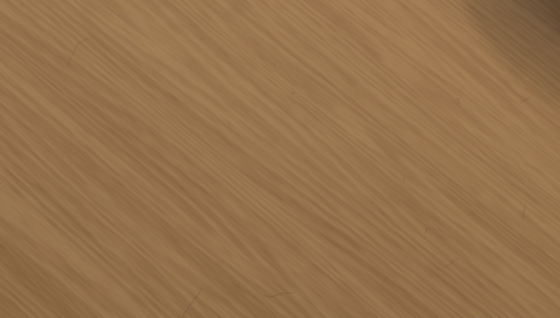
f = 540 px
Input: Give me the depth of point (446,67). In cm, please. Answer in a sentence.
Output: The camera depth at point (446,67) is 25.6 cm.
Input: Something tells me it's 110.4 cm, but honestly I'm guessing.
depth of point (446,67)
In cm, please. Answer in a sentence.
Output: The depth of point (446,67) is 25.6 cm.
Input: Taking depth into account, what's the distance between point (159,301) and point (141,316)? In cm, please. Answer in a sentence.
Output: In the real scene, point (159,301) and point (141,316) are separated by 0.8 cm, point to point.
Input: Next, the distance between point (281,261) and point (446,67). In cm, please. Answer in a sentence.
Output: As the crow flies, point (281,261) to point (446,67) is 12.3 cm.
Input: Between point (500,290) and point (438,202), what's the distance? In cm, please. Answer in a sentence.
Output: As the crow flies, point (500,290) to point (438,202) is 4.5 cm.
